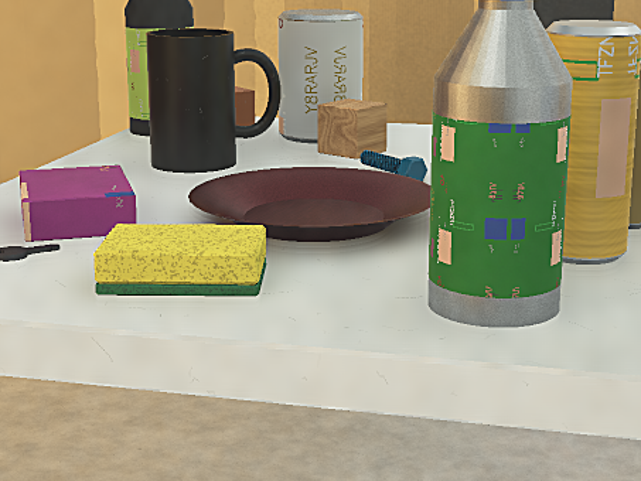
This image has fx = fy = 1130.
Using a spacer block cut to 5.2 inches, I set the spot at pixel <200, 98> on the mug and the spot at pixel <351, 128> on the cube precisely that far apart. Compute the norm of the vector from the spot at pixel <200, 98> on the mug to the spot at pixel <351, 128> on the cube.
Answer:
5.2 inches
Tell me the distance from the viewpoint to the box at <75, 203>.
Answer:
Approx. 27.3 inches
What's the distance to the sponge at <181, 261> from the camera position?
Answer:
Approx. 23.2 inches
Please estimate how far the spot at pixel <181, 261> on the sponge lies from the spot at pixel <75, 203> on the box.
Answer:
Approx. 5.3 inches
